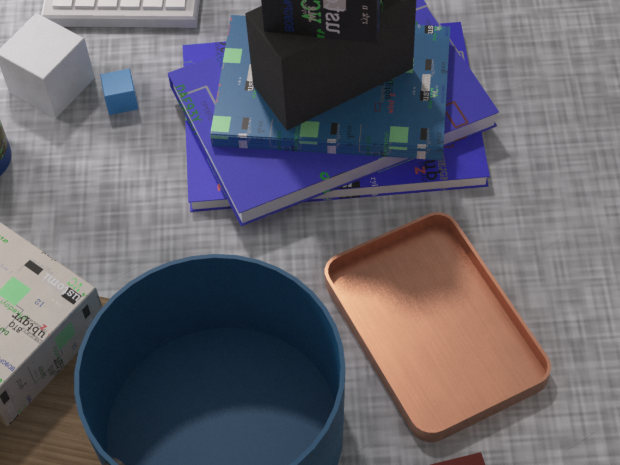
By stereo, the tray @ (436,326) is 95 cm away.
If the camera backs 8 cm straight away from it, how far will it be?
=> 103 cm
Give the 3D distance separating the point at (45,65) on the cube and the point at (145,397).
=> About 28.3 cm
